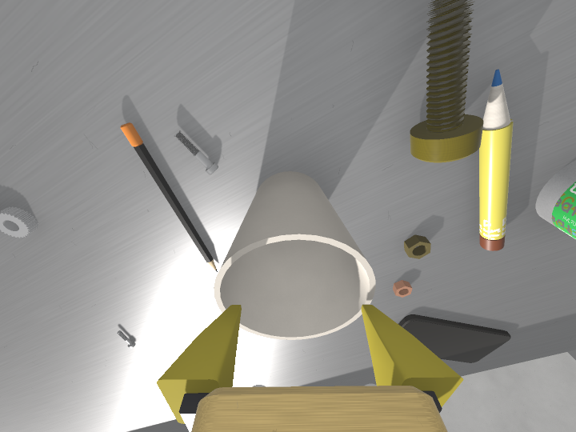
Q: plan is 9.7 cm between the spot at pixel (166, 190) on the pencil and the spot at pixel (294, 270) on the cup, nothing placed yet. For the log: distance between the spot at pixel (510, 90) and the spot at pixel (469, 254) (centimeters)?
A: 14.8 centimeters
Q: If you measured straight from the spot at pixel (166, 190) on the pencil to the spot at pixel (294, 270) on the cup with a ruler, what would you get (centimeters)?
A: 11.3 centimeters
